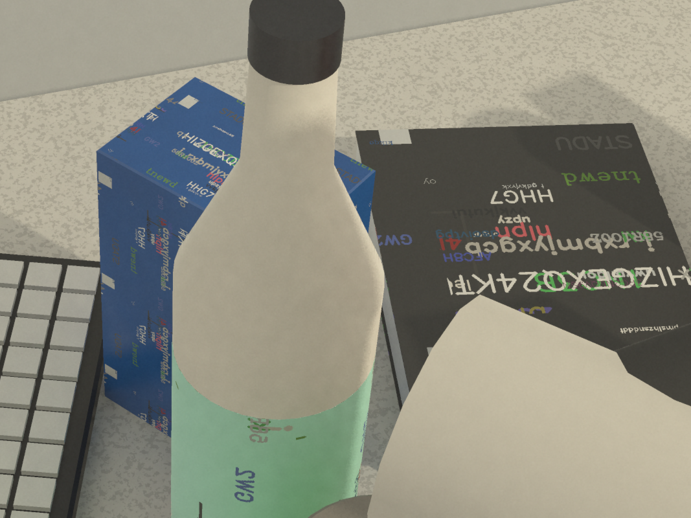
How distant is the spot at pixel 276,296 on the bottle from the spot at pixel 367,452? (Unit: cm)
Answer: 23.4 centimeters
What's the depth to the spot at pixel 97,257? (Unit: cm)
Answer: 86.7 centimeters
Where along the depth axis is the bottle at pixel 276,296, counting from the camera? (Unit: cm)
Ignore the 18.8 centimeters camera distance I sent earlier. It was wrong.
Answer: 57.1 centimeters
